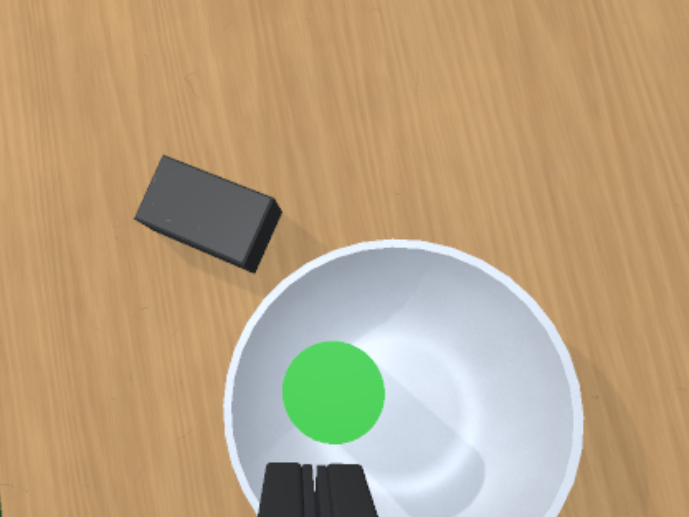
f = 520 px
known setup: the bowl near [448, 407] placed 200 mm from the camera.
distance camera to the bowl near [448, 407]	200 mm
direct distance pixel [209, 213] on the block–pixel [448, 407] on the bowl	118 mm
